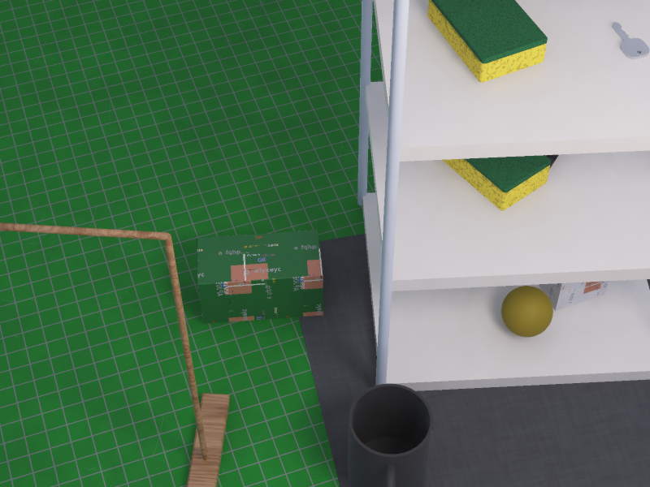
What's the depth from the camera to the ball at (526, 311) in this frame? roughly 1307 mm
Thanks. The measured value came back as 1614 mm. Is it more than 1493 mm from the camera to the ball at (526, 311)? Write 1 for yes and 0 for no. 1
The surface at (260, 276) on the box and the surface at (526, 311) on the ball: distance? roughly 362 mm
